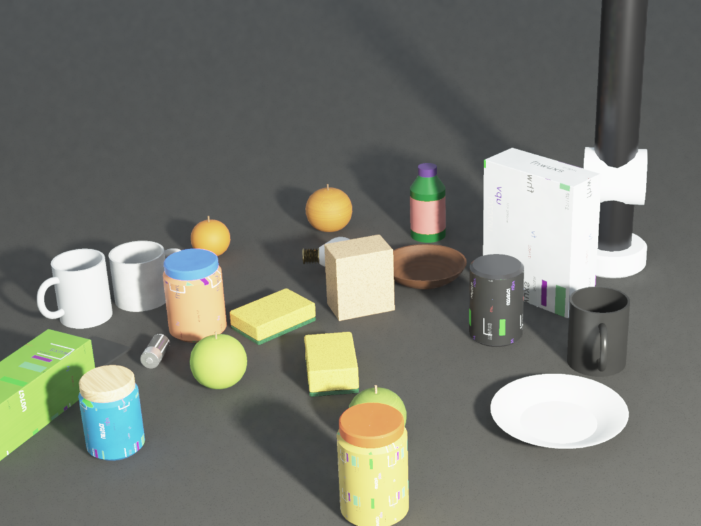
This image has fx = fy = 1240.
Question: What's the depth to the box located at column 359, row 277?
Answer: 1.77 metres

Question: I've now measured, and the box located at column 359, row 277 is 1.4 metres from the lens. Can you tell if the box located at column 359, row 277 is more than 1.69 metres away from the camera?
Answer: no

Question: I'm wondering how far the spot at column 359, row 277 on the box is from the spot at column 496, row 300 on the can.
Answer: 0.17 metres

